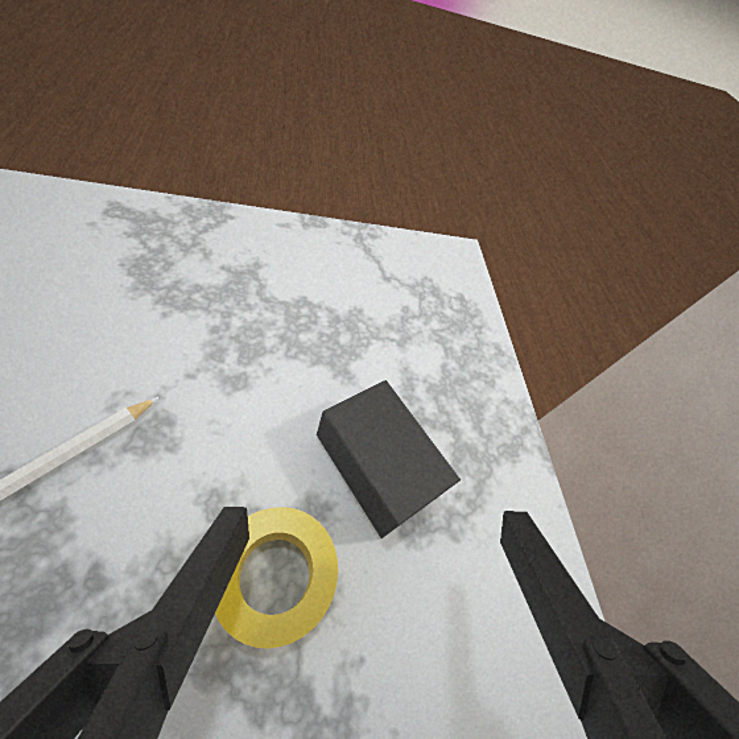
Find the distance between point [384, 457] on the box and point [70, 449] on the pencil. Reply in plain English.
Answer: The Euclidean distance from point [384, 457] on the box to point [70, 449] on the pencil measures 152 millimetres.
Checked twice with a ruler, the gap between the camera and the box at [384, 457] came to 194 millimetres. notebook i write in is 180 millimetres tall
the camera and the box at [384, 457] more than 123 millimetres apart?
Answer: Yep
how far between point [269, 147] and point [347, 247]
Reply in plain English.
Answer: As the crow flies, point [269, 147] to point [347, 247] is 1635 millimetres.
